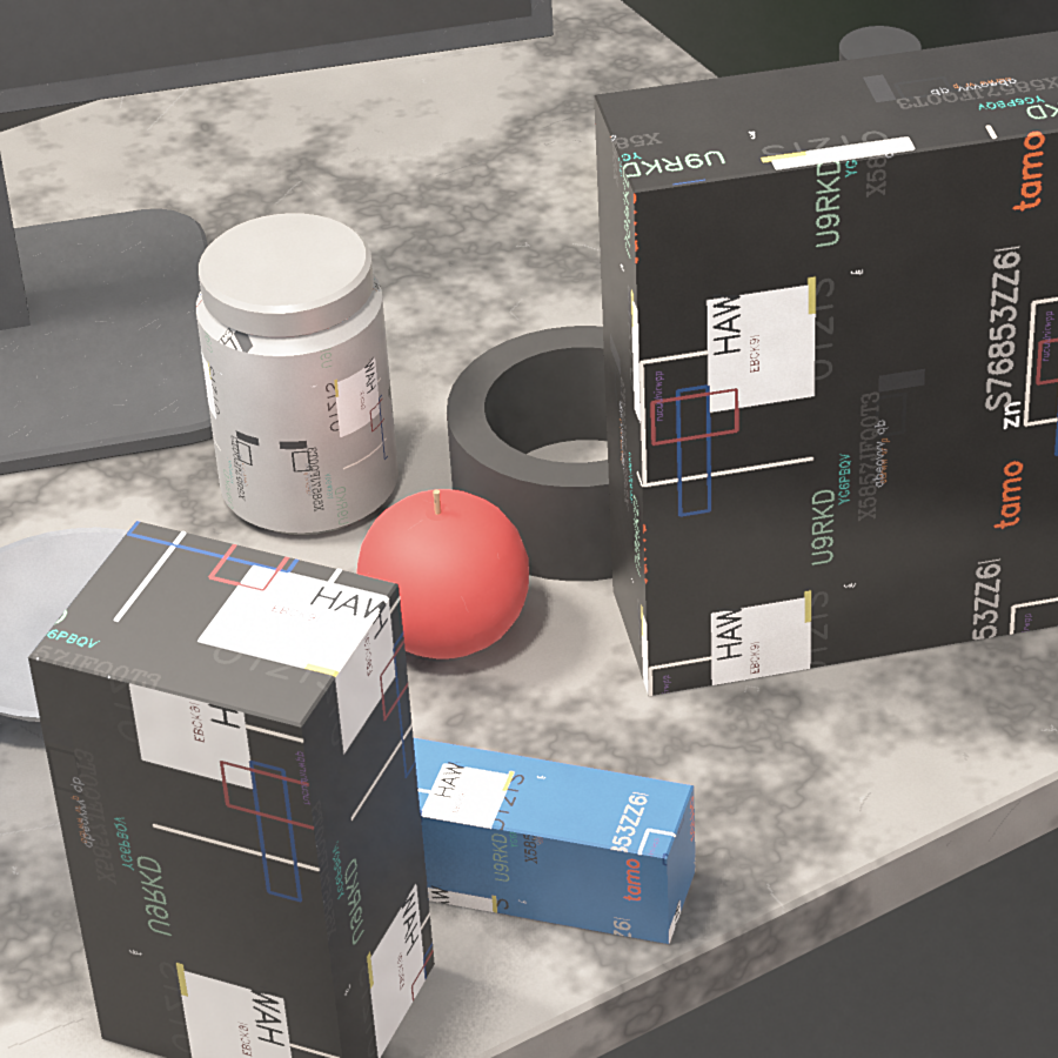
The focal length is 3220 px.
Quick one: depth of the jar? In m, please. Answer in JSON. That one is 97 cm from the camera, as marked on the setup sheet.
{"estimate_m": 0.97}
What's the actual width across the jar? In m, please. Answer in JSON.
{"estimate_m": 0.056}
